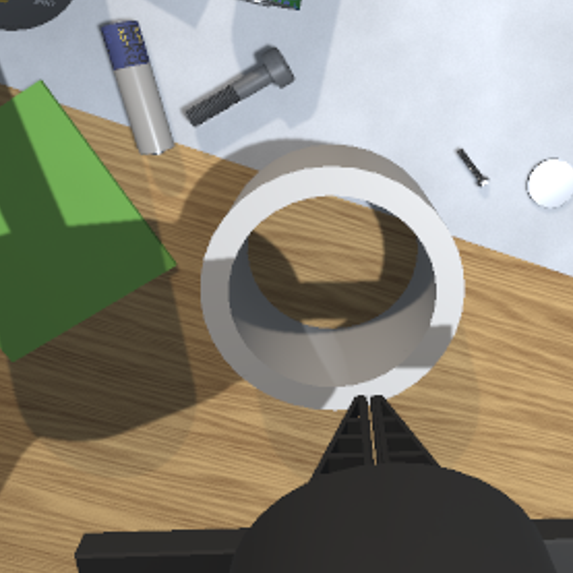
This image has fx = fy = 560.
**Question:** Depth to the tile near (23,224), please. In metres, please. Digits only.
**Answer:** 0.255

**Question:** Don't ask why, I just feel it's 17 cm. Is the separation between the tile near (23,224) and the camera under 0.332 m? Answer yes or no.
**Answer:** Yes.

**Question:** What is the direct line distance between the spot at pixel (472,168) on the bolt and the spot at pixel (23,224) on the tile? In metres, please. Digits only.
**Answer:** 0.194

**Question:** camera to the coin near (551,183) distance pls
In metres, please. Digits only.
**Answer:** 0.228

